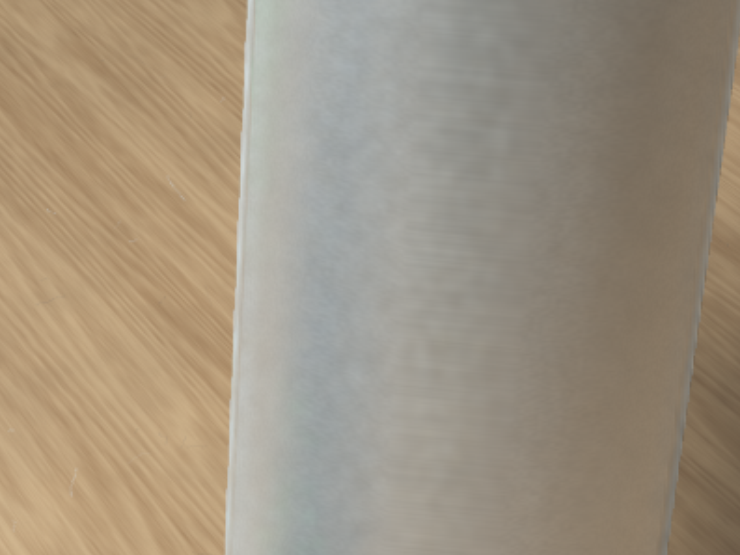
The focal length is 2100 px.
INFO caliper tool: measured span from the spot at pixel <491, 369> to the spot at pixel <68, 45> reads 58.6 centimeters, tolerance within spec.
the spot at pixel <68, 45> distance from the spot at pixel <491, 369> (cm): 58.6
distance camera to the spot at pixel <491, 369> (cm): 23.5
